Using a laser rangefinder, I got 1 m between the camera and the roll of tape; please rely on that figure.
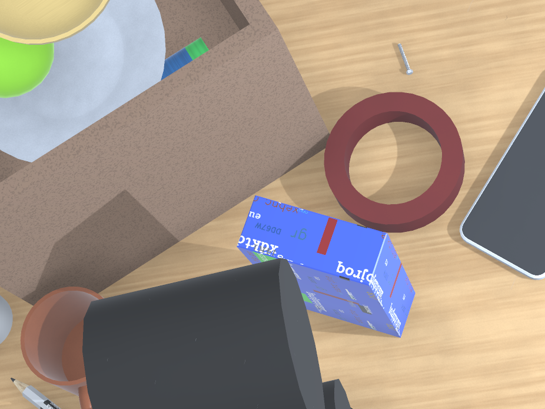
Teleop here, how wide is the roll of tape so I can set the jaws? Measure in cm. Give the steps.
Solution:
Distance = 100.0 cm (your figure)
Edge pixels: (335, 195), (456, 128)
Apparent size = sqrt((456 - 335)^2 + (195 - 128)^2) = 138 px
Focal length ≈ 1350 px
Physical size = distance * apparent size / focal length = 100.0 * 138 / 1350 = 10.2 cm
